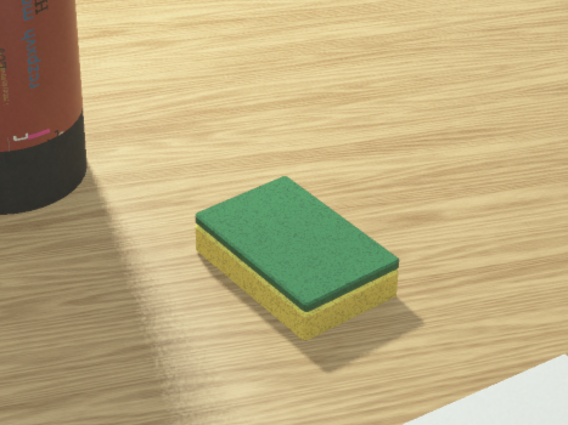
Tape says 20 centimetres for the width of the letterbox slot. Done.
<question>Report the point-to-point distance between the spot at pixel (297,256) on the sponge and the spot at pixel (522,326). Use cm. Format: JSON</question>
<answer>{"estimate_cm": 11.3}</answer>
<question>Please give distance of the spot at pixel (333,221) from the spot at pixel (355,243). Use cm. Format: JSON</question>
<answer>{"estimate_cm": 2.1}</answer>
